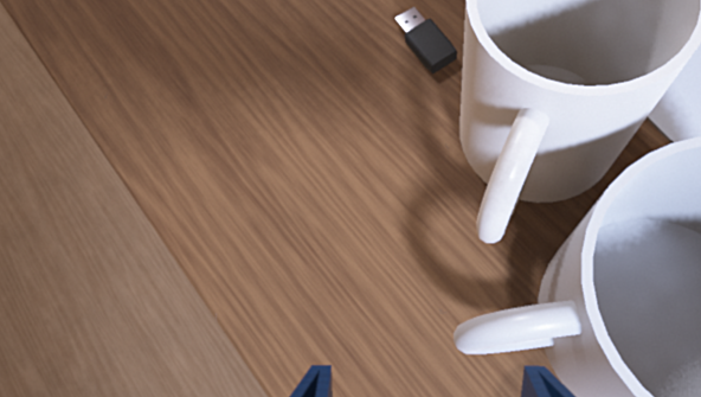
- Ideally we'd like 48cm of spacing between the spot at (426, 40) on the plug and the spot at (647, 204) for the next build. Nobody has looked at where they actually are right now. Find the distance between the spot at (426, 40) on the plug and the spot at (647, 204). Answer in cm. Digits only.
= 12.7
